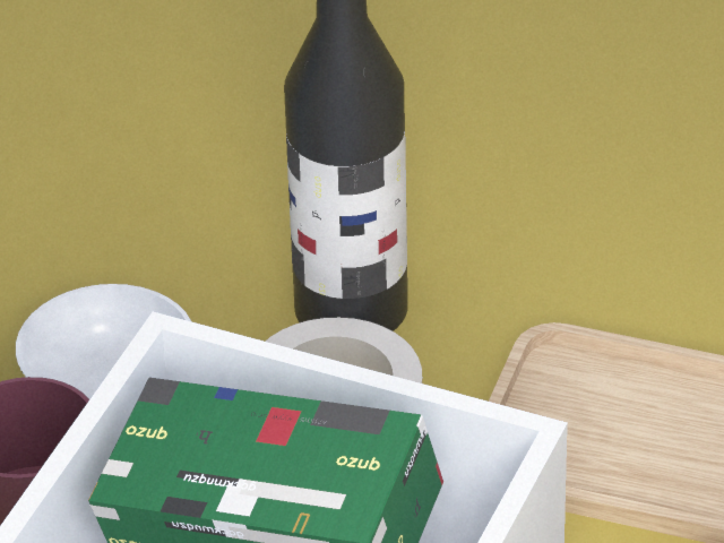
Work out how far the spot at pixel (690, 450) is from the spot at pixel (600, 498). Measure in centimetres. 8cm
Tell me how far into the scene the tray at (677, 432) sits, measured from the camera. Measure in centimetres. 208cm
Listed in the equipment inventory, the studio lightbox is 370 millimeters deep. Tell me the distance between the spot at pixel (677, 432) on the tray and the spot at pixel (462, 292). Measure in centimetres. 20cm
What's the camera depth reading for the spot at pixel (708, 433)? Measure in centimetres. 207cm
